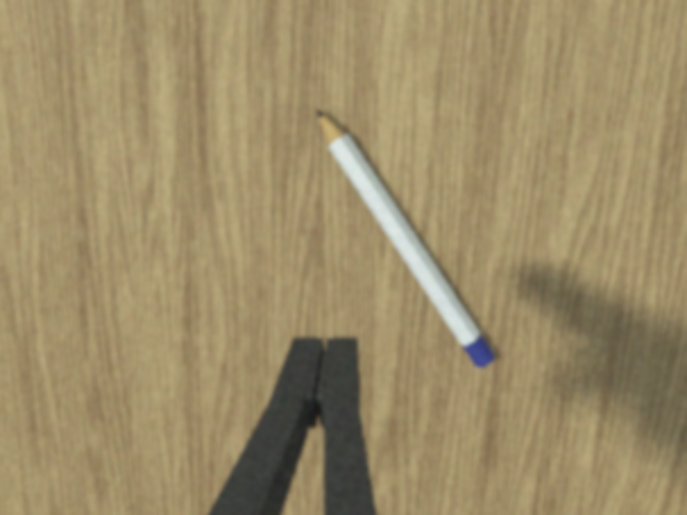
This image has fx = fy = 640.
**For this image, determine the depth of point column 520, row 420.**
29.1 centimetres.

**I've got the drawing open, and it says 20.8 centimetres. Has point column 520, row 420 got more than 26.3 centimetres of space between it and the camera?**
No.

